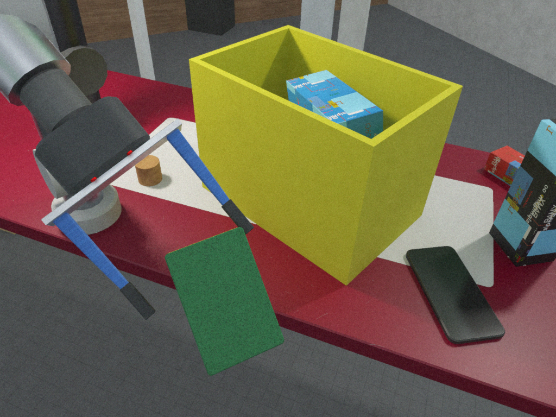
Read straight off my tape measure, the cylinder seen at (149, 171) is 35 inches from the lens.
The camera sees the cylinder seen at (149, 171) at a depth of 35 inches.
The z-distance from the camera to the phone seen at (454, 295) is 27.9 inches.
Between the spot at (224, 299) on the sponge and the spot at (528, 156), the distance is 21.9 inches.
